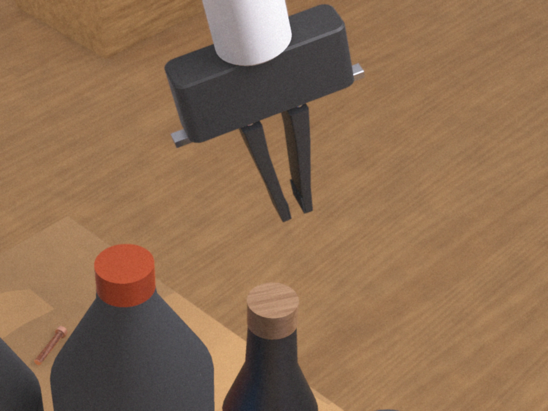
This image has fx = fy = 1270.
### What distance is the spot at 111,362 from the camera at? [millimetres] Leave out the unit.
644

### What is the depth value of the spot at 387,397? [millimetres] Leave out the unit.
2039

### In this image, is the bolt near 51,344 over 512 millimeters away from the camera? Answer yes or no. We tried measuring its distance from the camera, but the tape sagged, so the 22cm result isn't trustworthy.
yes

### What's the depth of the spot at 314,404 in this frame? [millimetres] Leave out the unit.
785

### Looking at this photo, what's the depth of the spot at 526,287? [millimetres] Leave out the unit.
2249

